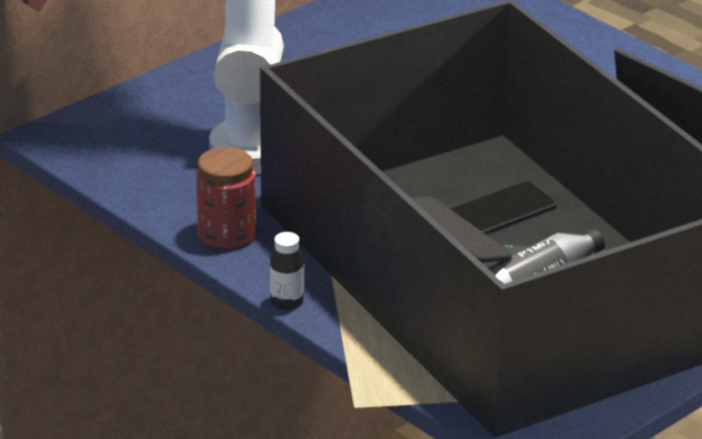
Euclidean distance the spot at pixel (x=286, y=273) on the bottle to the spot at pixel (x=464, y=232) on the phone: 0.24 m
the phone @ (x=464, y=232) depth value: 3.45 m
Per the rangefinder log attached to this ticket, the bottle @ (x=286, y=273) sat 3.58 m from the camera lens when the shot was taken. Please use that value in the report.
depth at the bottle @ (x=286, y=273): 3.58 m
